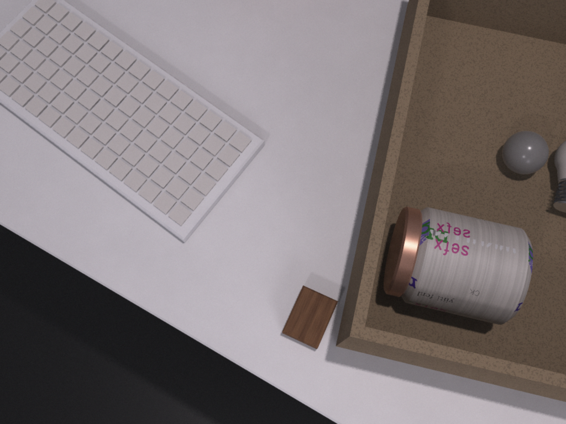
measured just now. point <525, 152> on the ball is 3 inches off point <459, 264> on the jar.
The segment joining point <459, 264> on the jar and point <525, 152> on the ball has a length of 3 inches.
